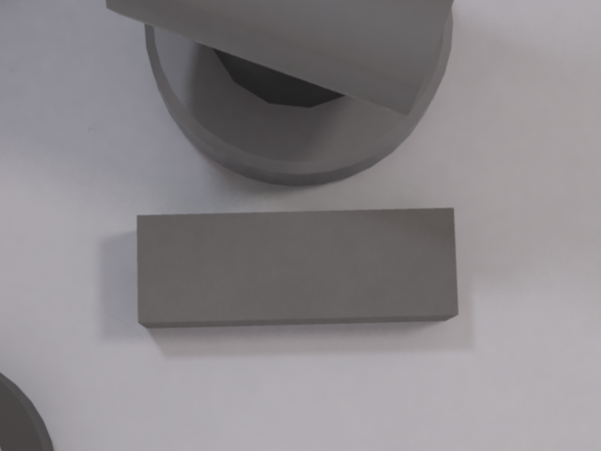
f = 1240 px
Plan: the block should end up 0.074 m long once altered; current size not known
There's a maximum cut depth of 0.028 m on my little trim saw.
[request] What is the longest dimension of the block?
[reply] around 0.123 m
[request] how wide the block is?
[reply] around 0.044 m
